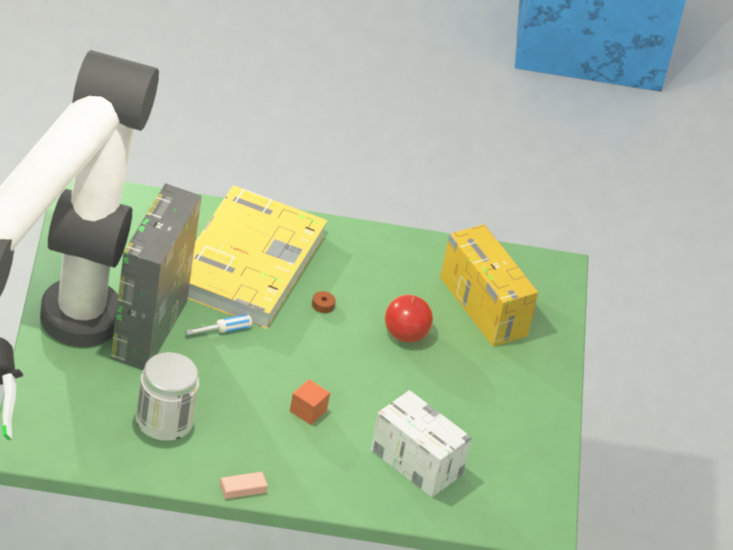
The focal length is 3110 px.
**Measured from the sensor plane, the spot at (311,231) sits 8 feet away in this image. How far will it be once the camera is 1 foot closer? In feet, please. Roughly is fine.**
7 feet

